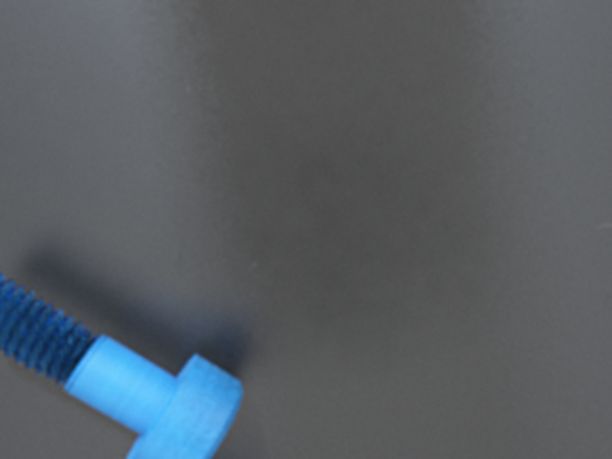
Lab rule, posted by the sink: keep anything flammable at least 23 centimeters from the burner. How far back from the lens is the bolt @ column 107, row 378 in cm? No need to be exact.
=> 17
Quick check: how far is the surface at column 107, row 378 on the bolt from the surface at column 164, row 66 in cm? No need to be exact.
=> 9
